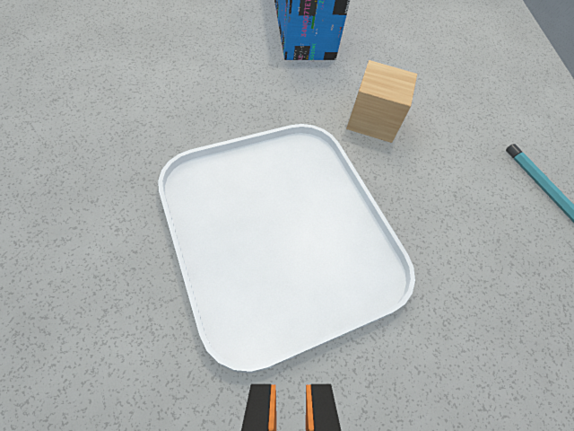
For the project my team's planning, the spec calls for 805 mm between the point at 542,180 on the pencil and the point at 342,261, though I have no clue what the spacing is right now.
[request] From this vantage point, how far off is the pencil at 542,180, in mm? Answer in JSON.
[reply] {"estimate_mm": 293}
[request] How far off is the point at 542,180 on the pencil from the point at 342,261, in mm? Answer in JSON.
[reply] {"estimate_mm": 197}
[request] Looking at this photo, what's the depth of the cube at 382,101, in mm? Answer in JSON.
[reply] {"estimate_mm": 277}
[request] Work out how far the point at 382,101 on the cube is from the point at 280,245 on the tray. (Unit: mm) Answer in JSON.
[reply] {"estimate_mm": 144}
